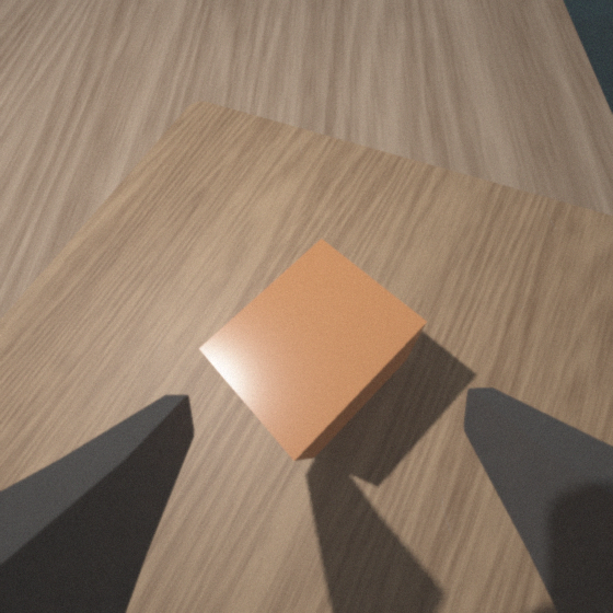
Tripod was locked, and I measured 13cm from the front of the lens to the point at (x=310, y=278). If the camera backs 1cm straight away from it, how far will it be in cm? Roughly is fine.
14cm

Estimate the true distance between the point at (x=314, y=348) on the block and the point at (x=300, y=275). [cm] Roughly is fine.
~3cm

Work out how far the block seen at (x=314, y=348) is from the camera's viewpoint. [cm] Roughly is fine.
~12cm

